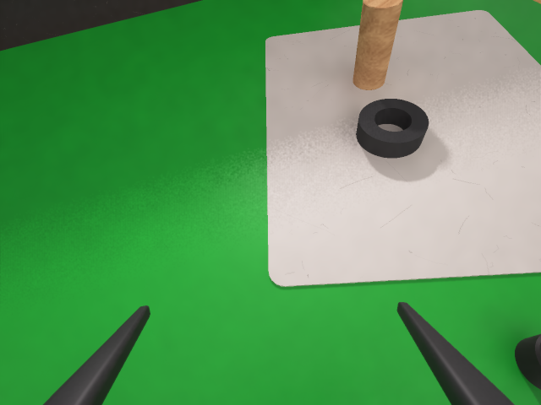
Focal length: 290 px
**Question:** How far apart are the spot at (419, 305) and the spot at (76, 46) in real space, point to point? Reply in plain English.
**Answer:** Just about 58.8 centimeters.

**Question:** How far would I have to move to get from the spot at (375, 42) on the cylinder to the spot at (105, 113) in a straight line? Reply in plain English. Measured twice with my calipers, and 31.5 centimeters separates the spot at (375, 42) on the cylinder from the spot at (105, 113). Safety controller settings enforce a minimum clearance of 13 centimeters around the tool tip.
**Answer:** Straight line: 31.5 centimeters.

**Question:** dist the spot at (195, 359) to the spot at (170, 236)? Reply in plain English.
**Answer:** It comes to 9.8 centimeters.

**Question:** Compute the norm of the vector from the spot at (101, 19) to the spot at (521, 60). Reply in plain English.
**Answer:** 68.3 centimeters

